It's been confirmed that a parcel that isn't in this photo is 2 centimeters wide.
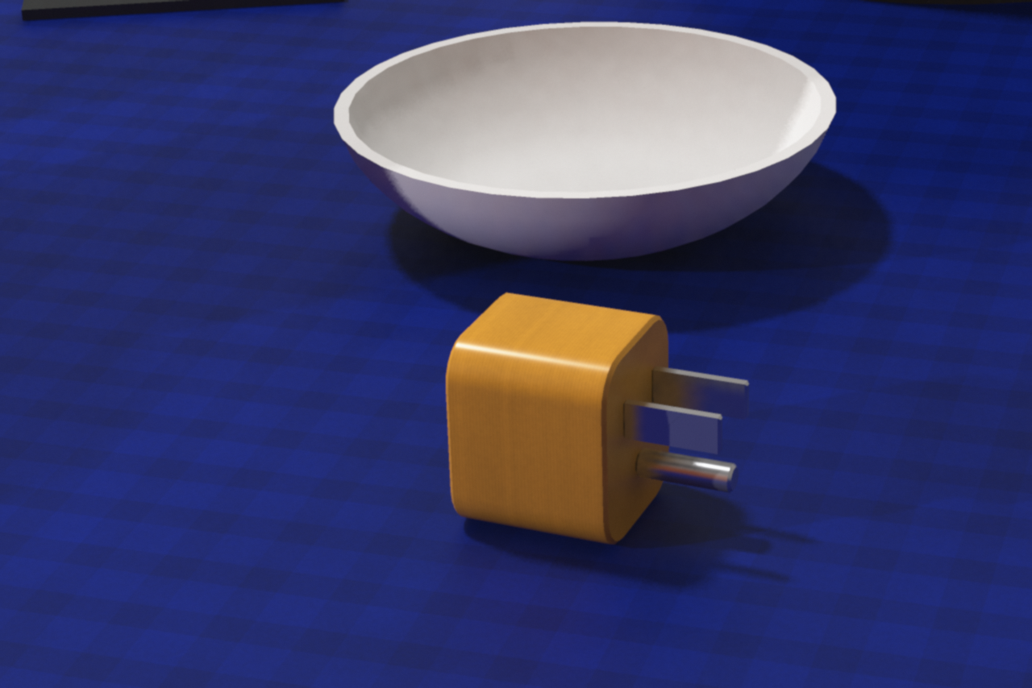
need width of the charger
My estimate is 4.4 centimeters.
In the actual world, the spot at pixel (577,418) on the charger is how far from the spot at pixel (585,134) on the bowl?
Roughly 17.4 centimeters.
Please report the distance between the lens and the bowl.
Estimated at 58.4 centimeters.
